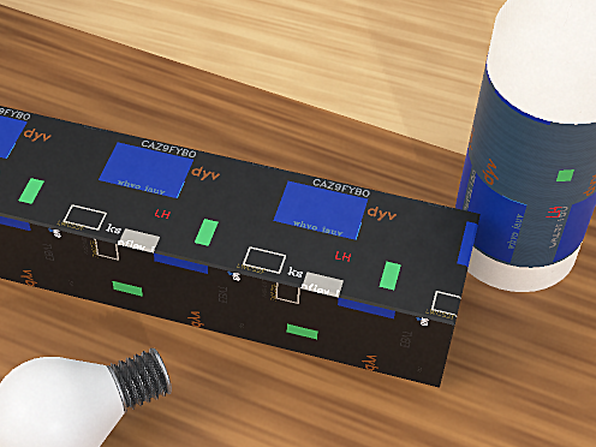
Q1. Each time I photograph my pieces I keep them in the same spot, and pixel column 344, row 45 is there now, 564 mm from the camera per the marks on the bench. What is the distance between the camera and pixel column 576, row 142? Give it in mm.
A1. 406

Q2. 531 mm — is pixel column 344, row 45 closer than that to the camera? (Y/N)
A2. N

